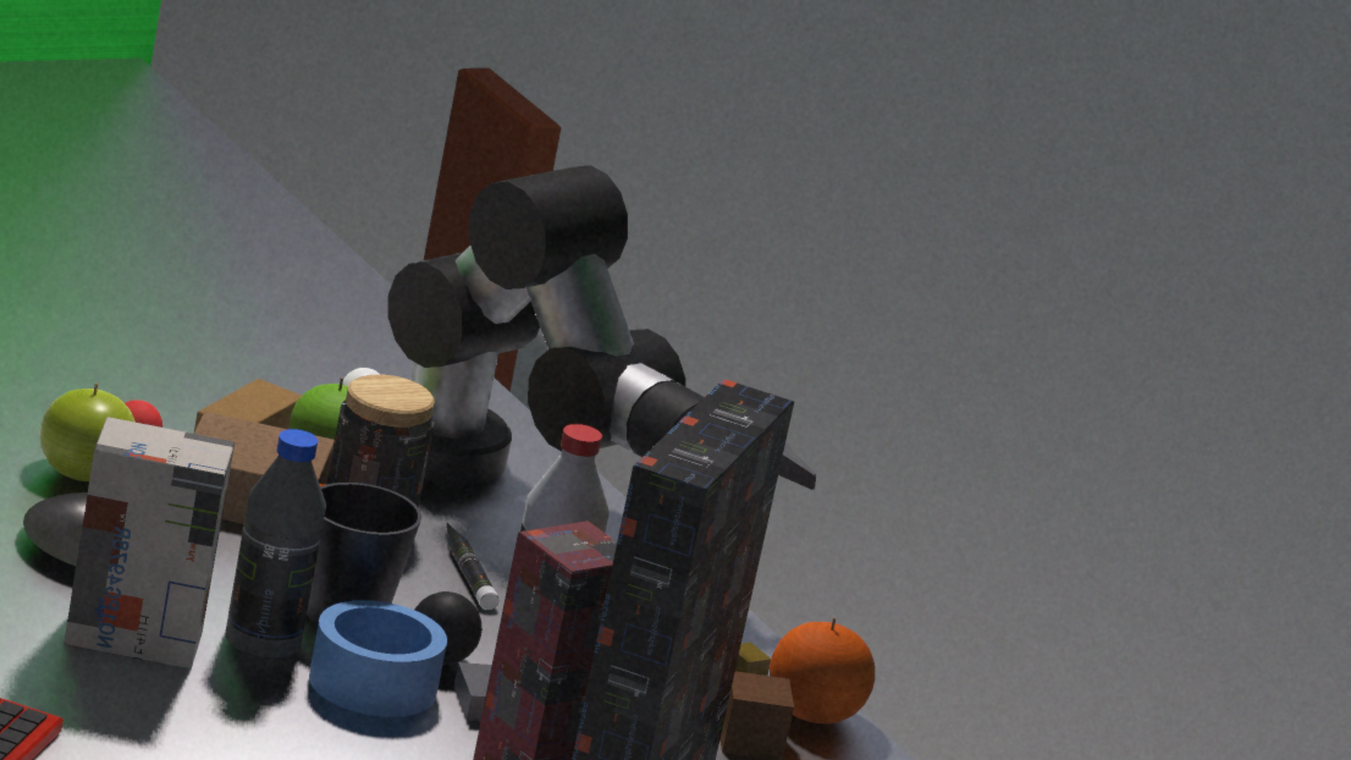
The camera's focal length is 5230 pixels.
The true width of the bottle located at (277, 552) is 0.06 m.
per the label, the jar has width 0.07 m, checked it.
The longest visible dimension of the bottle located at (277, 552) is 0.17 m.
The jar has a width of 0.07 m.
